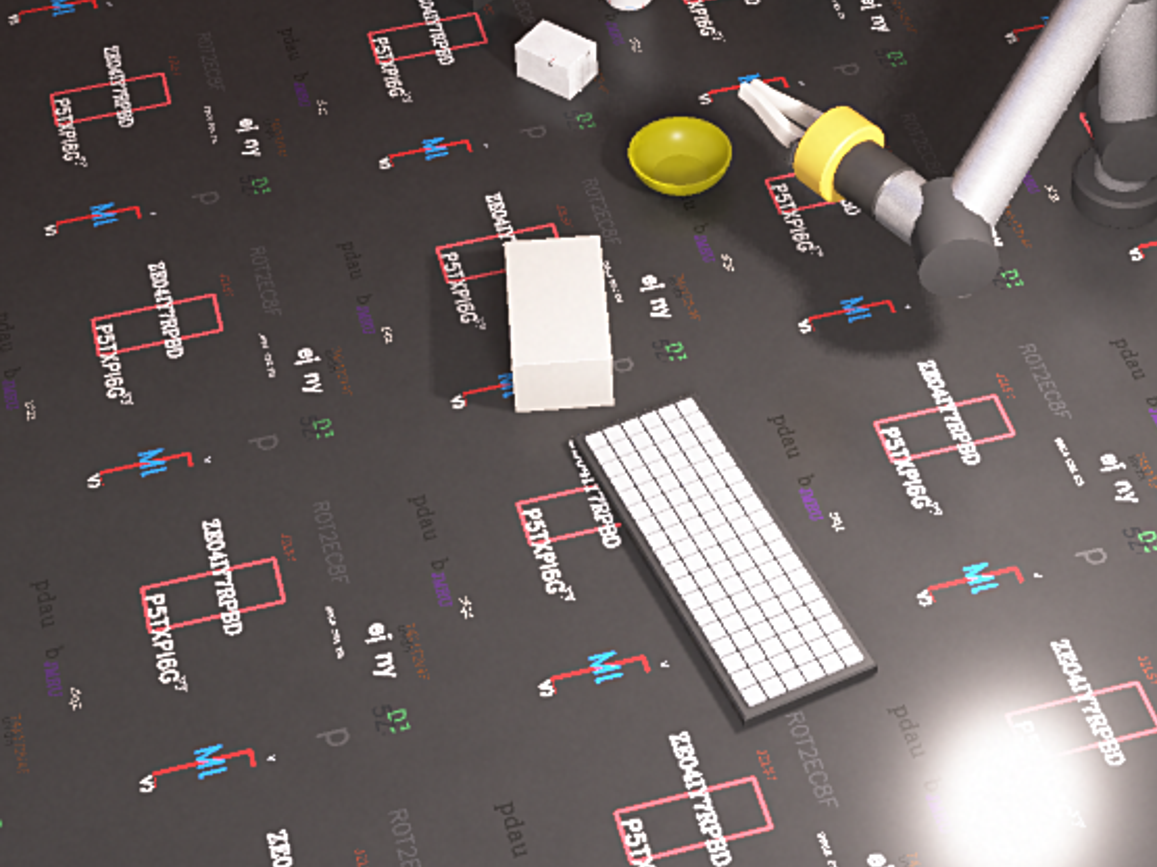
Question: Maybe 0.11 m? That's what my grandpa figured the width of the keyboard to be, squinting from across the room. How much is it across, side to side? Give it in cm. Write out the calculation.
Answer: Depth ≈ 232.1 cm
Endpoints: (664, 592), (781, 520)
Apparent size = √((781 − 664)² + (592 − 520)²) = 137 px
Focal length ≈ 2580 px
Real size = depth × apparent size ÷ focal length = 232.1 × 137 ÷ 2580 = 12.3 cm
